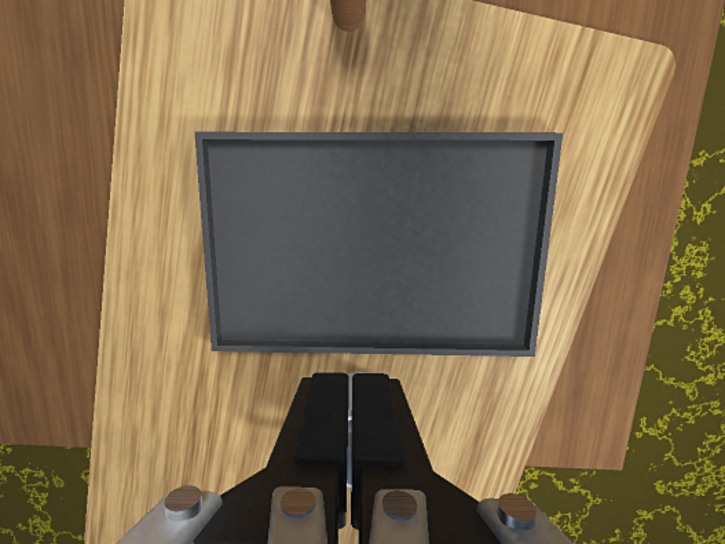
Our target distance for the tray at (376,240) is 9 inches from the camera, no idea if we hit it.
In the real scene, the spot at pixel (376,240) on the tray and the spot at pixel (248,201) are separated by 5 inches, point to point.
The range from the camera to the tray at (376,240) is 15 inches.
